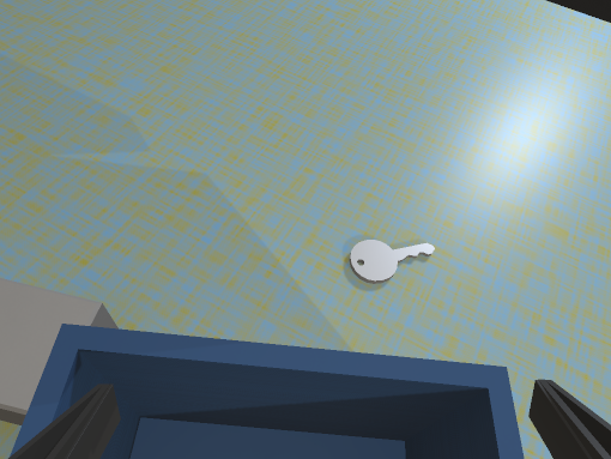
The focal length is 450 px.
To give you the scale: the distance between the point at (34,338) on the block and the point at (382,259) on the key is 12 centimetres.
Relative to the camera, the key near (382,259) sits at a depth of 18 centimetres.
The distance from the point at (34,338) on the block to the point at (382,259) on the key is 12 centimetres.
